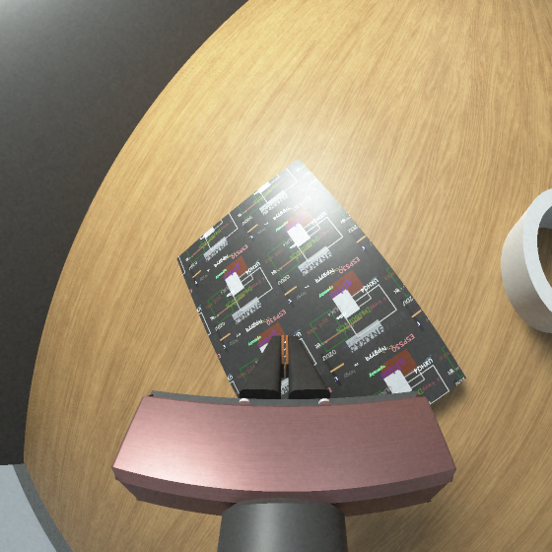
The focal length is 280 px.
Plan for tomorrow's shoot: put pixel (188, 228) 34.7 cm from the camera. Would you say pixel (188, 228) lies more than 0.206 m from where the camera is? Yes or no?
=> Yes
